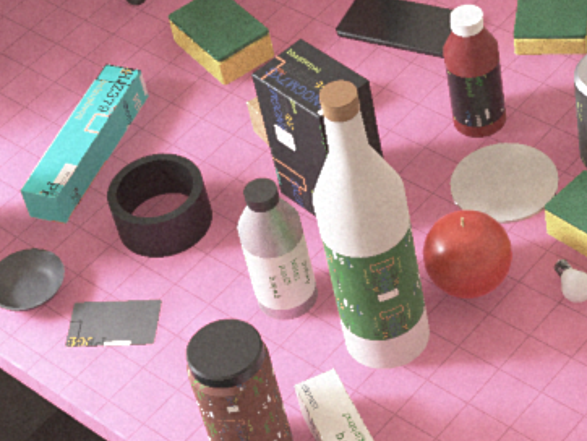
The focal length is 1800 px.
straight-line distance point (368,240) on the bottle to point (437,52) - 43 cm.
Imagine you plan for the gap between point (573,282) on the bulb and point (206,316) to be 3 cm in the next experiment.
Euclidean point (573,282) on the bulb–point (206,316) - 34 cm.
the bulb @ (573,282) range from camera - 159 cm.
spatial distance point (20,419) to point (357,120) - 114 cm.
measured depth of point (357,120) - 142 cm.
